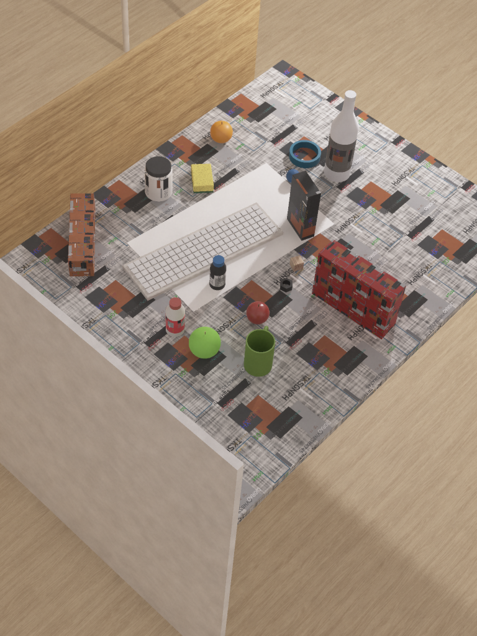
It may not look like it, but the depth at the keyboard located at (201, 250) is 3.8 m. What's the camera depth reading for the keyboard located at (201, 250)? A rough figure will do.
3.8 m.
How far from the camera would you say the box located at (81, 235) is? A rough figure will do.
3.7 m.
